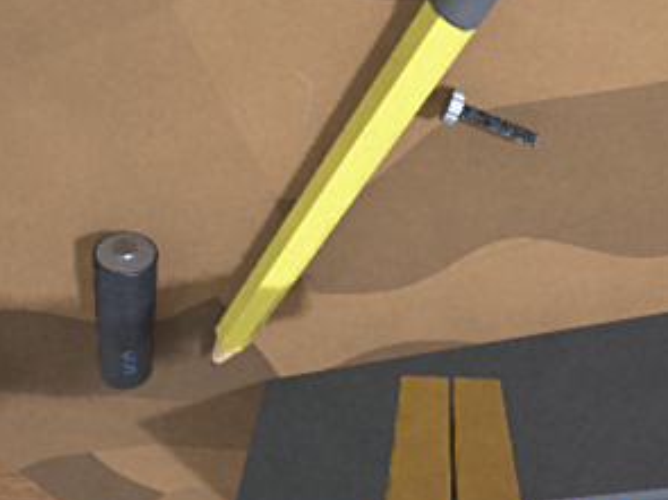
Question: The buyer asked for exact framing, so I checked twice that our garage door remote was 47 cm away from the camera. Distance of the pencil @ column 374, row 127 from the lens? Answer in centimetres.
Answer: 13.2

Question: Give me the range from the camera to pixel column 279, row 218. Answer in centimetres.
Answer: 16.6

